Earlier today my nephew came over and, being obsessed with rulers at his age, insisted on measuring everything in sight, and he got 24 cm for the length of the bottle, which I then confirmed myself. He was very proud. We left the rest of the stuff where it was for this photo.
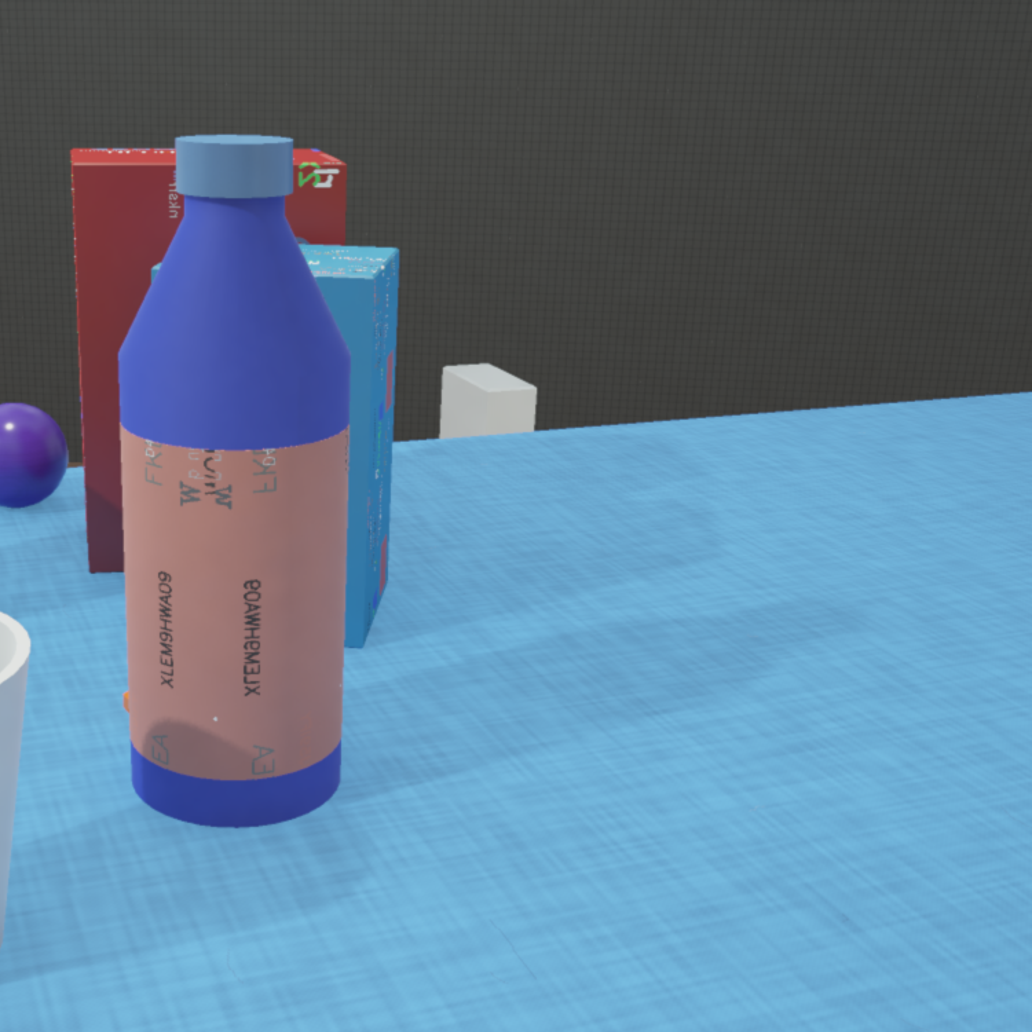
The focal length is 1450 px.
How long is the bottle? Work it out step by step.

Actual span ≈ 24.0 cm (your figure)
No estimate is needed, so the answer is 24.0 cm.
